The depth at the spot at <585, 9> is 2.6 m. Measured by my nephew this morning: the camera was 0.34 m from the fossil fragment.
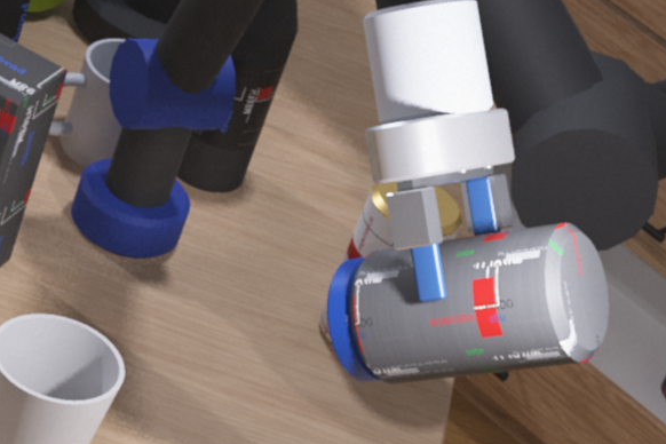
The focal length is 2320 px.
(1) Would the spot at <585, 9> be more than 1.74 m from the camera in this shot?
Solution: yes
